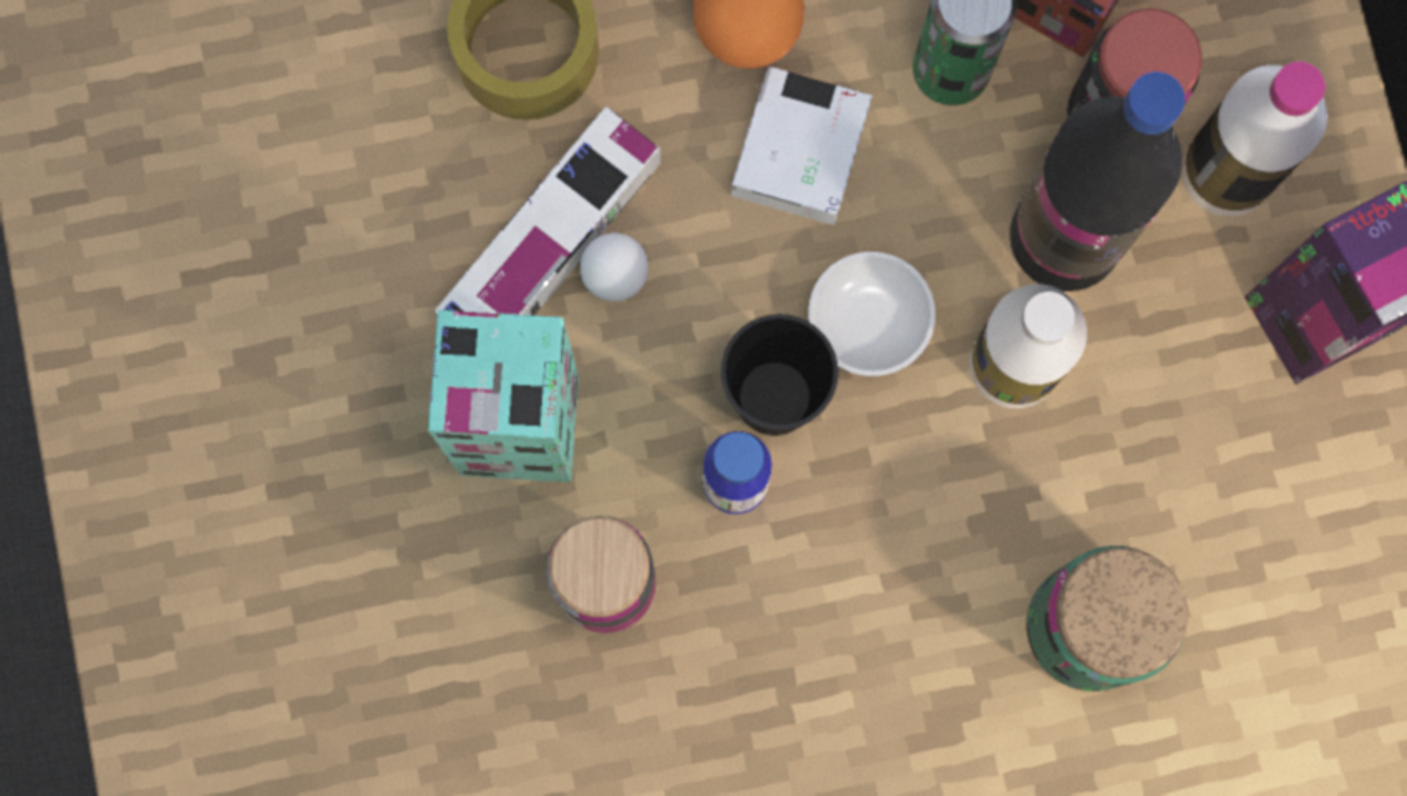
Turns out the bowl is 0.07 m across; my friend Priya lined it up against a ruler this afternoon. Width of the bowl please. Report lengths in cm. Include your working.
Physical size = 7.0 cm (given)
So the width is 7.0 cm.
